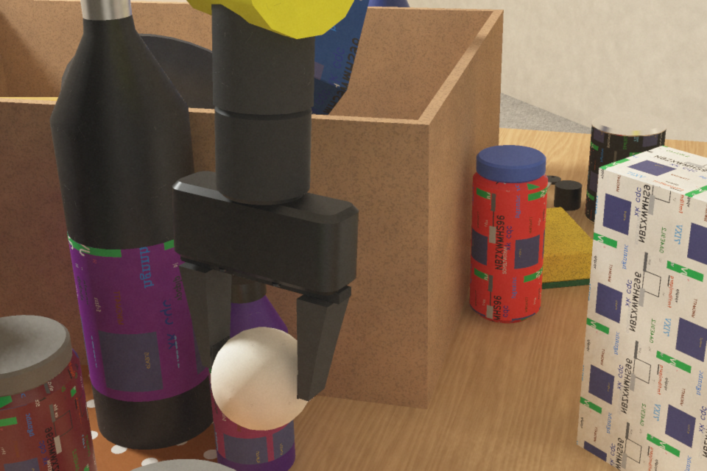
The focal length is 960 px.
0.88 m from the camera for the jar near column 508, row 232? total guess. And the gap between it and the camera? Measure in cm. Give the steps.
Actual size ≈ 15.1 cm
Edge pixels: (506, 322), (511, 145)
Size in the image = √((511 − 506)² + (322 − 145)²) = 177 px
Distance = focal length × actual size / size in the image = 960 × 15.1 / 177 = 81.9 cm
